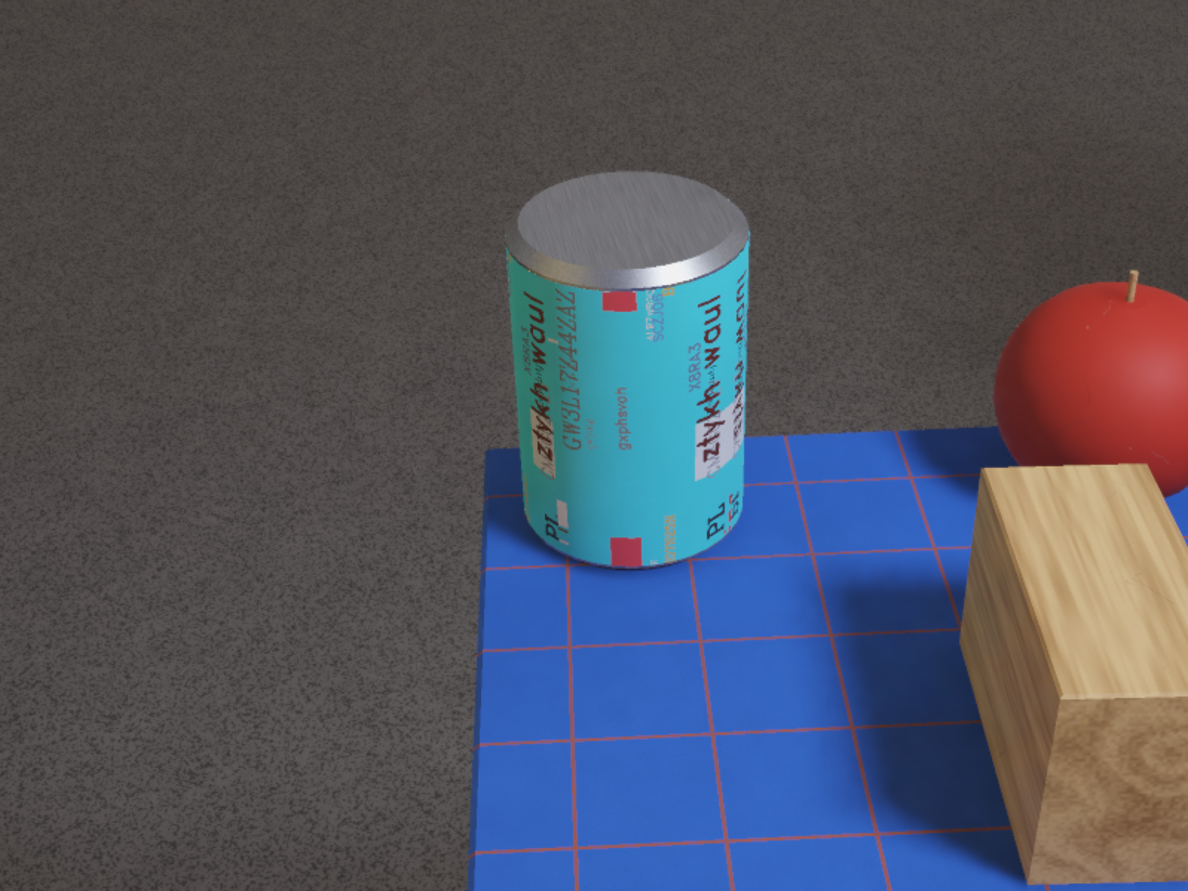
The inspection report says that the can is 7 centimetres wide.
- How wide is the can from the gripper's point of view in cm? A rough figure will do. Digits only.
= 7
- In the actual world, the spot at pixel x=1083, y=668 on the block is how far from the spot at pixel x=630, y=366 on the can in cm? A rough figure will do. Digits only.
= 16
